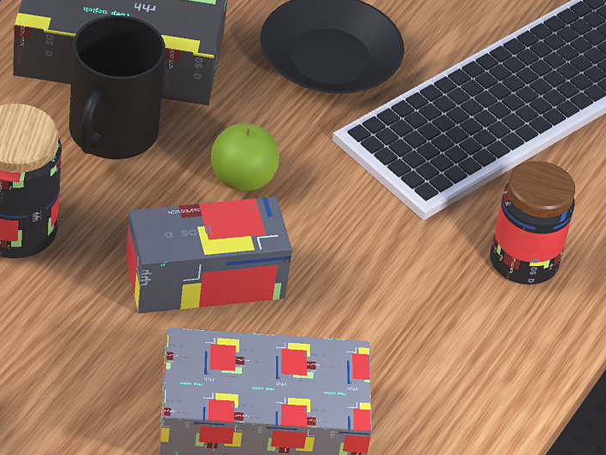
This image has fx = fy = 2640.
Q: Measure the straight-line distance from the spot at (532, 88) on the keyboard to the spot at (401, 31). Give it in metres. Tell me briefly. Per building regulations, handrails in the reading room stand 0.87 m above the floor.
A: About 0.15 m.
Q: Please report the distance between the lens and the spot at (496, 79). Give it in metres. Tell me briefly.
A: About 2.6 m from the camera.
